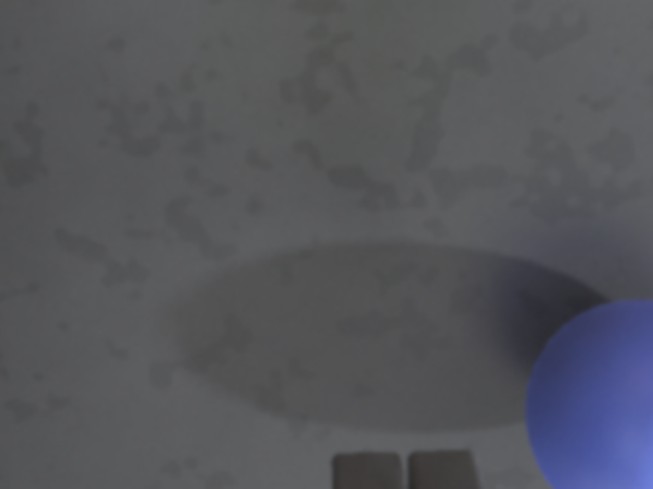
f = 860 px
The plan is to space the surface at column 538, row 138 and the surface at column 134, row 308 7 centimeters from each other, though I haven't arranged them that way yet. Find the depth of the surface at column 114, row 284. 17 centimeters
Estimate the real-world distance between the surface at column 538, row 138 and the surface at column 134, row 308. 8.5 centimeters
